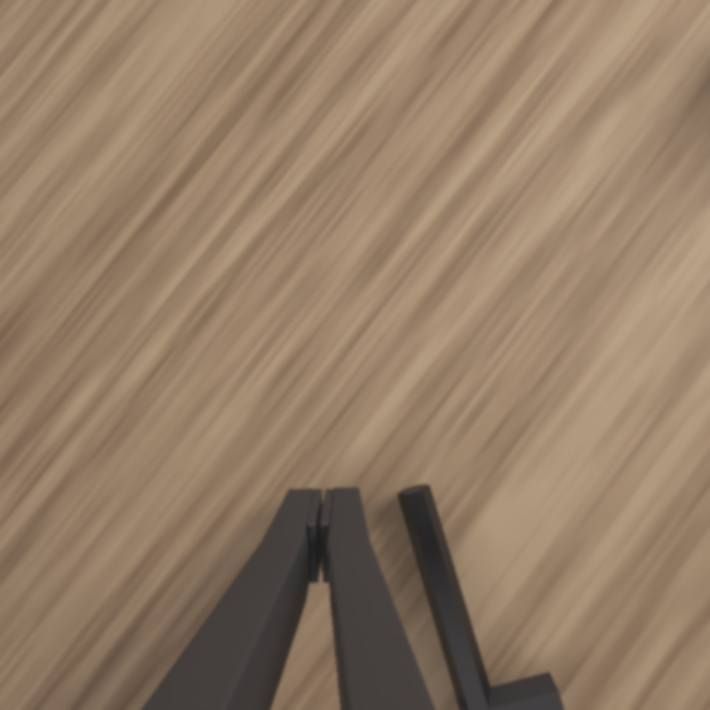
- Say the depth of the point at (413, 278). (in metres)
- 0.124 m
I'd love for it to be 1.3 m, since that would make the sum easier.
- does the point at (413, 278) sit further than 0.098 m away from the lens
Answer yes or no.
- Yes
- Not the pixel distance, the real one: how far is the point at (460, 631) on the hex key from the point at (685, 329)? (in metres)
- 0.097 m
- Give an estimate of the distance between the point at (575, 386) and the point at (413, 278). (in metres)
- 0.053 m
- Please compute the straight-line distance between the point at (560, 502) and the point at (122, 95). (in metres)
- 0.177 m
